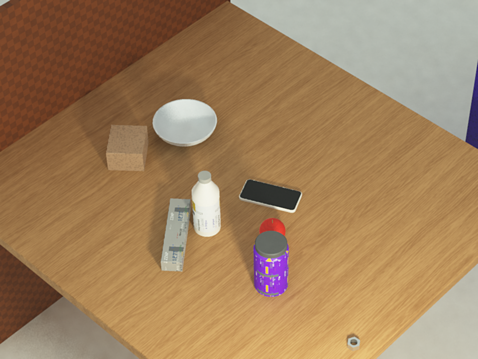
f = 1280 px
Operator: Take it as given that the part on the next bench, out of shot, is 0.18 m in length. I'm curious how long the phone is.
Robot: ~0.14 m
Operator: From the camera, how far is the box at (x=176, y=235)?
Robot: ~2.98 m
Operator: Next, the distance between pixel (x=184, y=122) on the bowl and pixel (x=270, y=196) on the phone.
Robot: ~0.34 m
